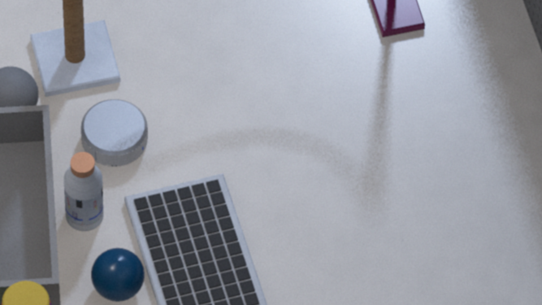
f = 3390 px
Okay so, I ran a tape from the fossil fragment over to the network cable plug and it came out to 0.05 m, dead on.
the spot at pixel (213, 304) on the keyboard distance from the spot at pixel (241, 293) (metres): 0.04
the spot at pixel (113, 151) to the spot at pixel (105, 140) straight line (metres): 0.02
